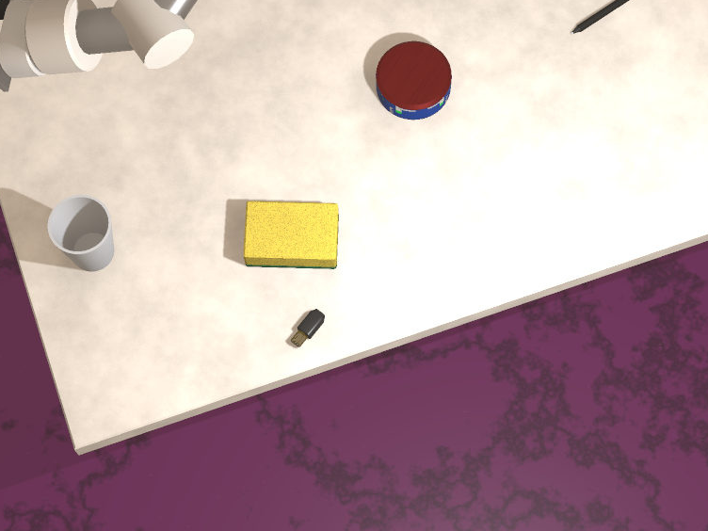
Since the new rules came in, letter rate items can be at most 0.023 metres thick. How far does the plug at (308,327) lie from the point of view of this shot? 1.79 metres.
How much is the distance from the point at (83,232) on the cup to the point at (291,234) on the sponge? 0.23 metres.
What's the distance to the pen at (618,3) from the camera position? 1.92 metres.
